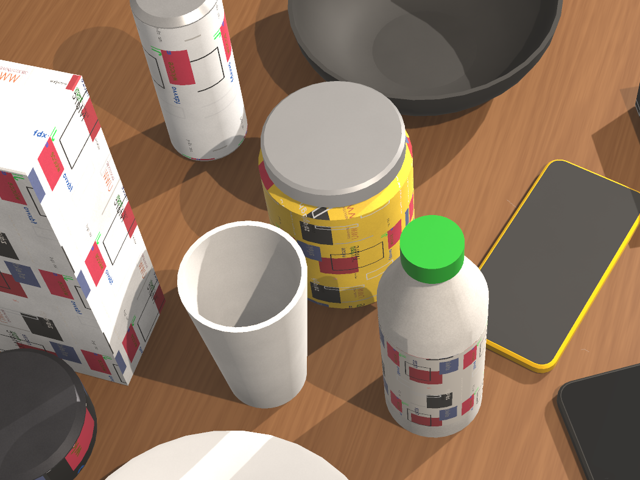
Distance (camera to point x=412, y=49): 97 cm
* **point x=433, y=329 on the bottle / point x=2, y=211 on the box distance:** 25.2 cm
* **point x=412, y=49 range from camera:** 97 cm
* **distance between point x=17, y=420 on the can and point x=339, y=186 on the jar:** 26.1 cm
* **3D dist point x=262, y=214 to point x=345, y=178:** 17.4 cm
